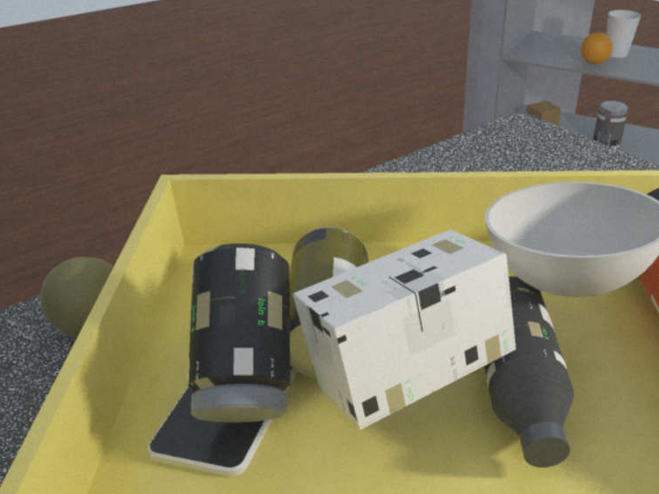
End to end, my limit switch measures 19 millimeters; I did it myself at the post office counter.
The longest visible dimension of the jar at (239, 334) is 118 millimeters.
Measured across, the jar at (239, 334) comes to 64 millimeters.
